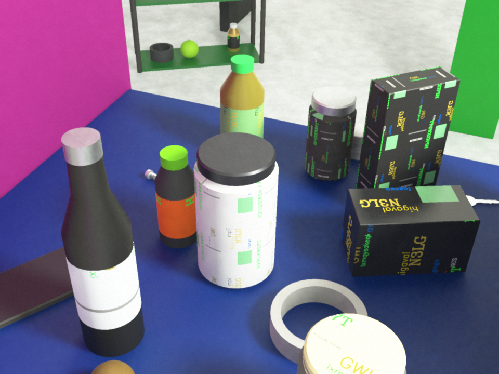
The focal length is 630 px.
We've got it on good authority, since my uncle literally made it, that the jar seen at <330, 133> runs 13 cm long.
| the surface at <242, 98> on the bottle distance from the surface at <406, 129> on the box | 23 cm |
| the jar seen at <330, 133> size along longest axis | 13 cm |
